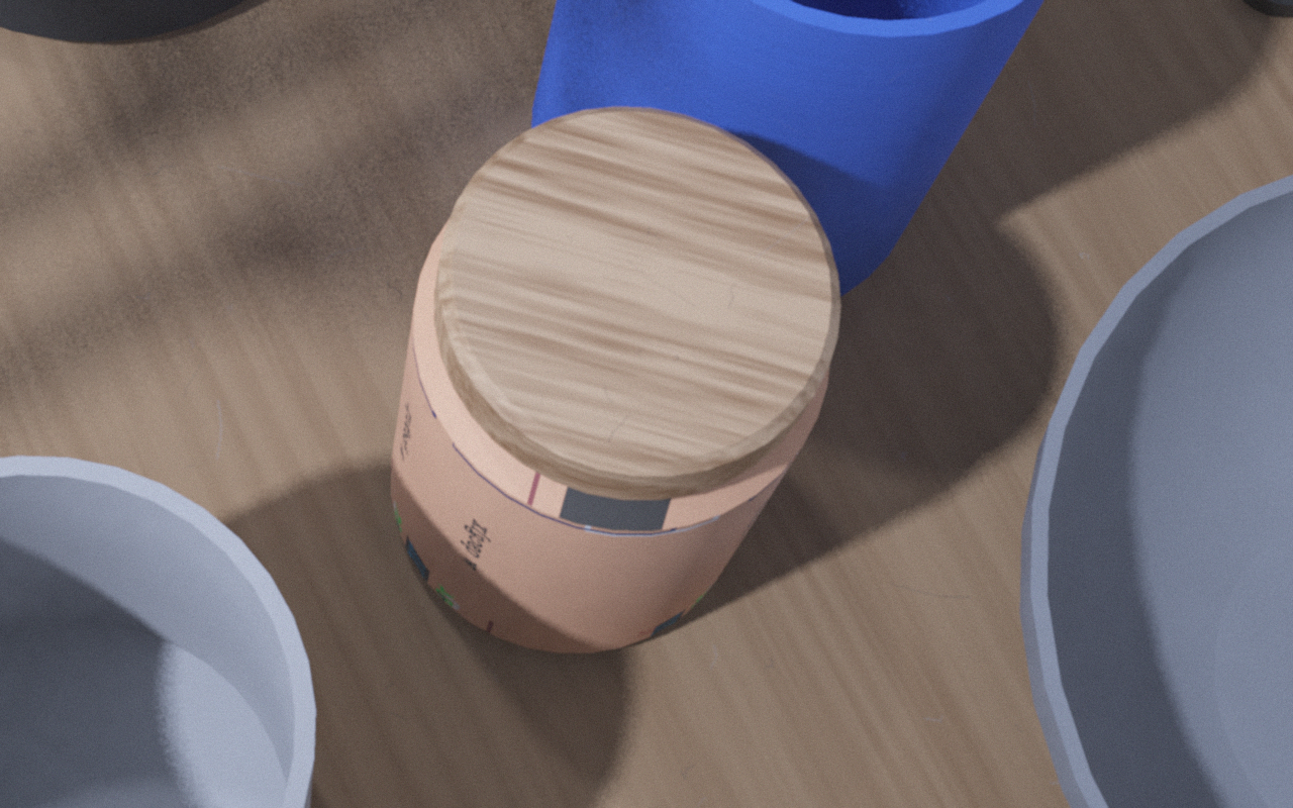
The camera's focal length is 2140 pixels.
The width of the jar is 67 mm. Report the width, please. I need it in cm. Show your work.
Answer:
Real span = 6.7 cm (given)
Answer: 6.7 cm
